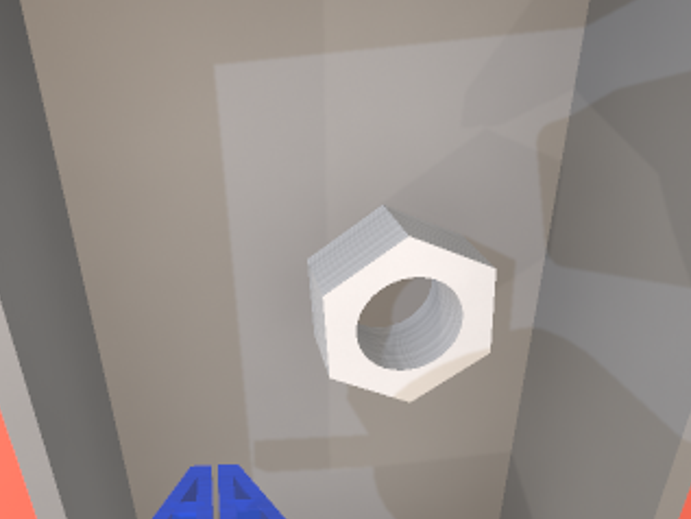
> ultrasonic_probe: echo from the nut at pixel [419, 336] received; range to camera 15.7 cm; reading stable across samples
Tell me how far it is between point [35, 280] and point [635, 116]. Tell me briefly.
11.4 cm
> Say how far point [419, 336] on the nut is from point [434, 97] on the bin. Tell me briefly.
Straight line: 5.5 cm.
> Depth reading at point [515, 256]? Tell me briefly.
Depth: 16.5 cm.
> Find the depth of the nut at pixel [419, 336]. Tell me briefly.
No need to estimate: it's 15.7 cm.
